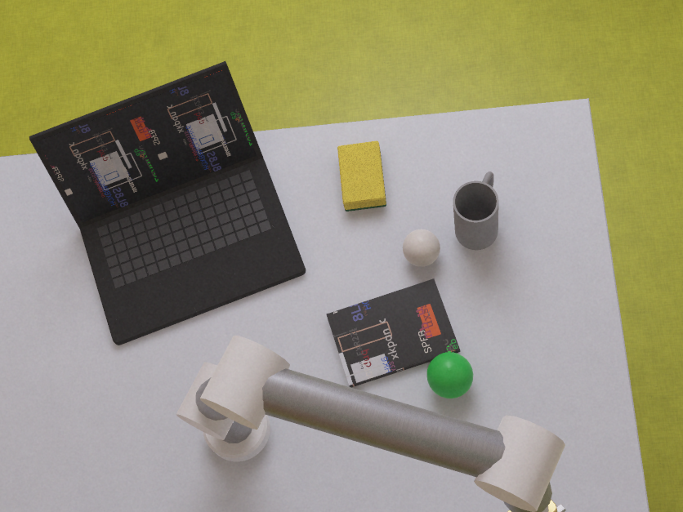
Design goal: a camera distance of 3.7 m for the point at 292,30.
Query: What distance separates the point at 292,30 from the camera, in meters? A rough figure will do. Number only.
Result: 2.8
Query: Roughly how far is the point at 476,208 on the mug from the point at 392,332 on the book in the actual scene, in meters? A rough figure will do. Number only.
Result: 0.2
